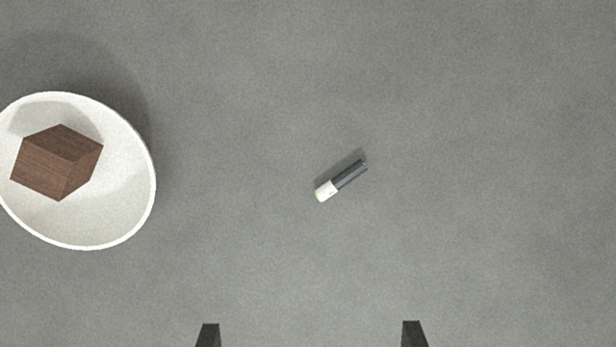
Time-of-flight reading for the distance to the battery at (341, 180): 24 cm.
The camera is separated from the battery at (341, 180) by 24 cm.
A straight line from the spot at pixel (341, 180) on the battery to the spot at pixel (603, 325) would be 21.5 cm long.
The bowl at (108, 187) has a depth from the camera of 24.8 cm.
